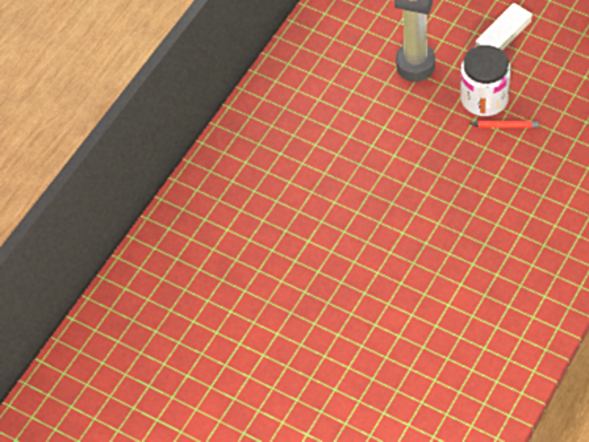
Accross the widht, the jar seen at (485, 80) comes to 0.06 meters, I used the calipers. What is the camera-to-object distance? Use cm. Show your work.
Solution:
Real size ≈ 6.0 cm (your figure)
Endpoints: (462, 80), (509, 80)
Apparent size = 509 - 462 = 47 px
Focal length ≈ 1780 px
Distance = focal length * real size / apparent size = 1780 * 6.0 / 47 = 227.2 cm
